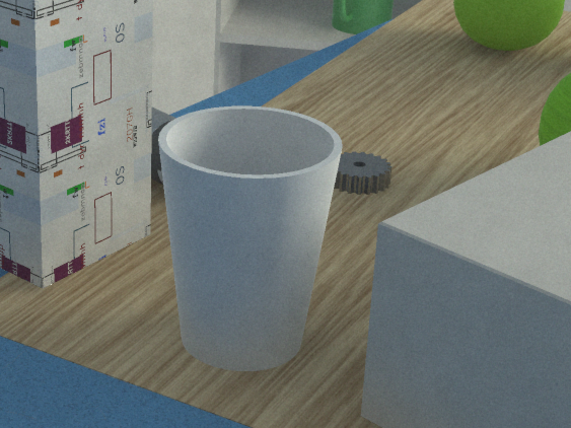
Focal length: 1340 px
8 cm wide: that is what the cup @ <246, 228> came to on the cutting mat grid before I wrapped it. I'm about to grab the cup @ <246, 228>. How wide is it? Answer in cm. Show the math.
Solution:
Real size = 8.0 cm (as stated)
There's nothing to calculate: the width is 8.0 cm.
